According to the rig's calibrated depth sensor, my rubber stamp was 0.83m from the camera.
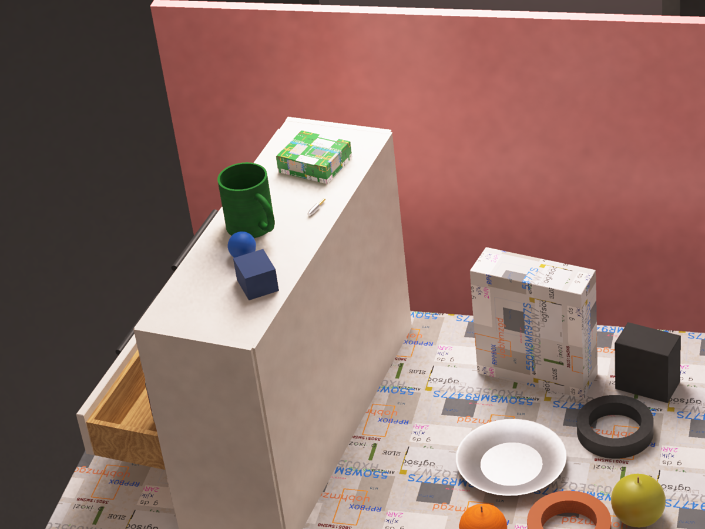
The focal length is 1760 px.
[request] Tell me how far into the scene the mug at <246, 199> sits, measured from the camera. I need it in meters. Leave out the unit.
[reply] 2.36
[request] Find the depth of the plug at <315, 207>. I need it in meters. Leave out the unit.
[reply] 2.43
